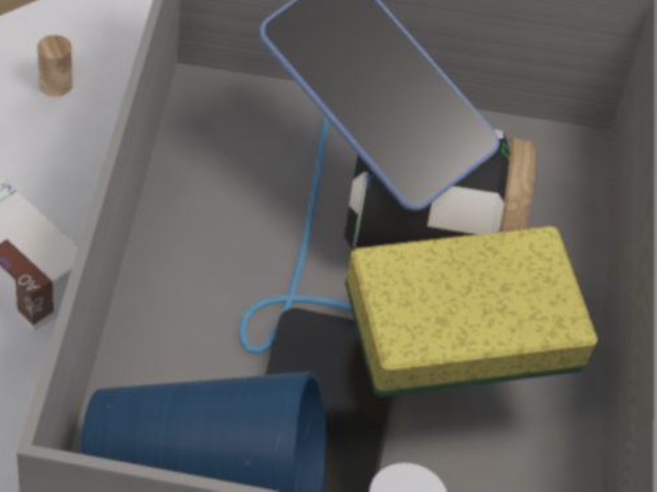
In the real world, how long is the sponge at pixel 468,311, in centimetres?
approx. 11.8 centimeters
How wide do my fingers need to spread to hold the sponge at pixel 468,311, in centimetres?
approx. 7.8 centimeters
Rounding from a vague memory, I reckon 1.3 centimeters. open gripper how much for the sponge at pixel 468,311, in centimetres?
approx. 7.8 centimeters
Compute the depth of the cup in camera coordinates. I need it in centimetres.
approx. 84.2 centimeters
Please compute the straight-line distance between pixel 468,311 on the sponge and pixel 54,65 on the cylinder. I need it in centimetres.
approx. 34.9 centimeters
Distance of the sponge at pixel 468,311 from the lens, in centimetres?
approx. 86.5 centimeters
